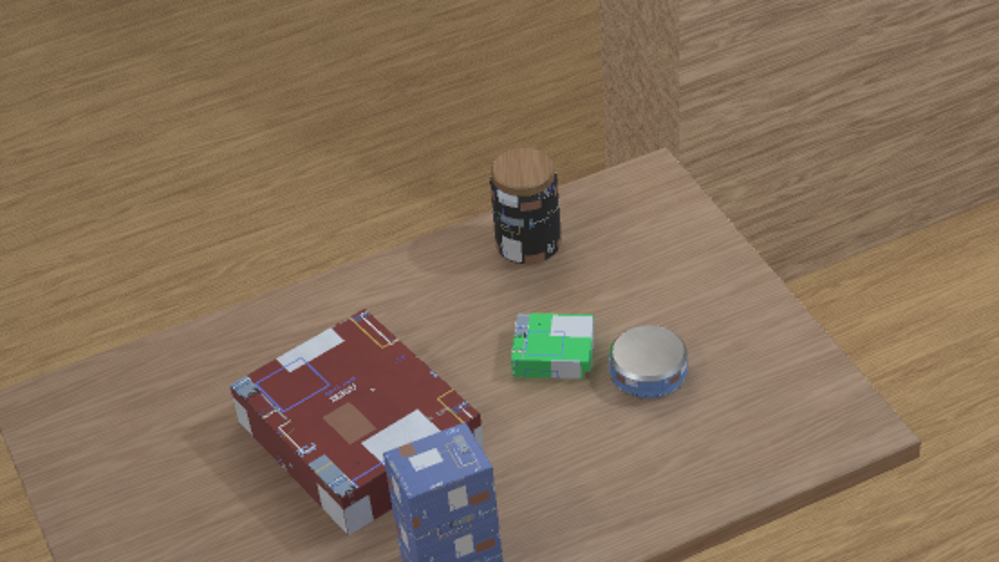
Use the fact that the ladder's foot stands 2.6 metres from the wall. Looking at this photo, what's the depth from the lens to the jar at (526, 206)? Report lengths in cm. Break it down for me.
True size ≈ 13.1 cm
Opposite edges: (521, 148), (529, 262)
Size in the image = √((529 − 521)² + (262 − 148)²) = 114 px
Focal length ≈ 1900 px
Distance from the camera = focal length × true size ÷ size in the image = 1900 × 13.1 ÷ 114 = 218.3 cm
